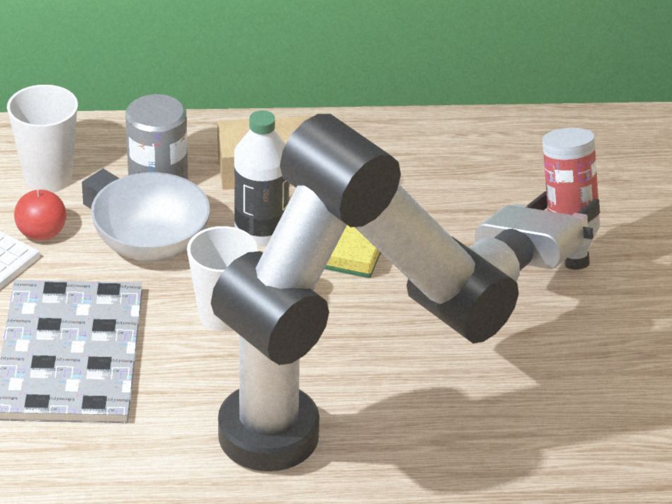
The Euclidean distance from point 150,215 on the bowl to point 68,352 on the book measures 0.26 m.
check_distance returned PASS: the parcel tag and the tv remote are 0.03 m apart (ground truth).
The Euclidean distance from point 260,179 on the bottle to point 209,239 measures 0.11 m.
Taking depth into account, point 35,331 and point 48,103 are 0.34 m apart.
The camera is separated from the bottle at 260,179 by 2.45 m.
